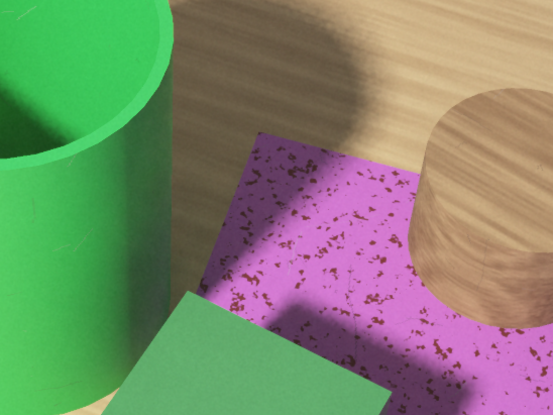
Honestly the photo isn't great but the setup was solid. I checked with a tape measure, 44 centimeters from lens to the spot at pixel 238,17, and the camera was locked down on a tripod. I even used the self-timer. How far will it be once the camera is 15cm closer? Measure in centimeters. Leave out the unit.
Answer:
29
